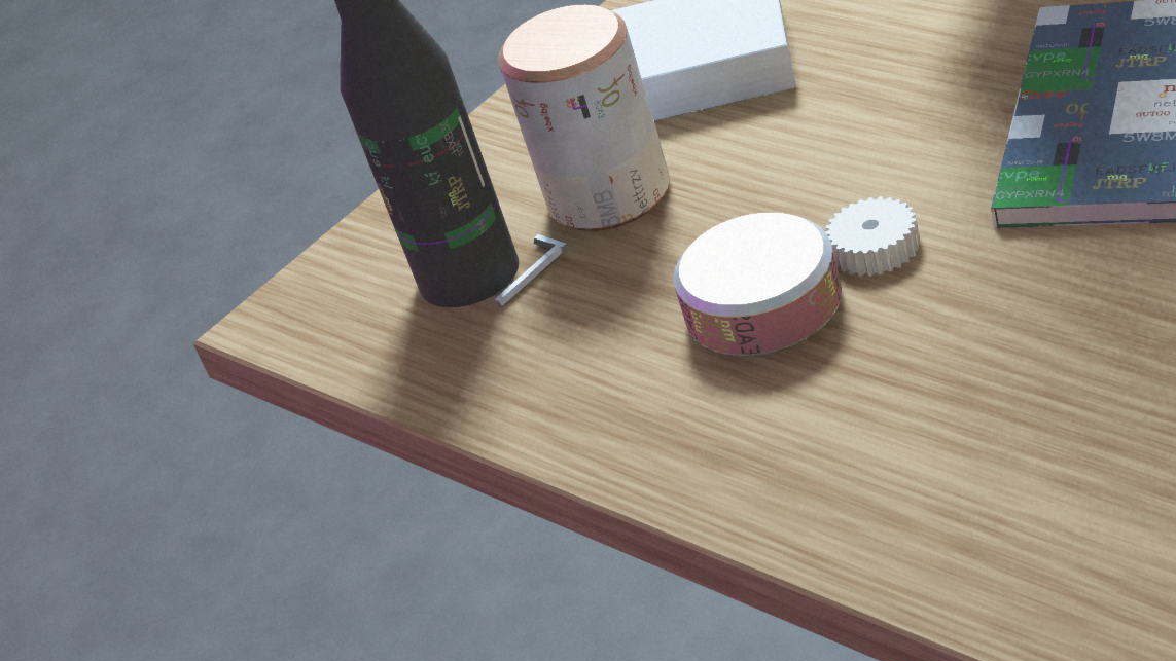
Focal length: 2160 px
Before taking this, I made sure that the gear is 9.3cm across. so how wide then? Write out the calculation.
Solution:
Physical span = 9.3 cm (your figure)
No estimate is needed, so the answer is 9.3 cm.
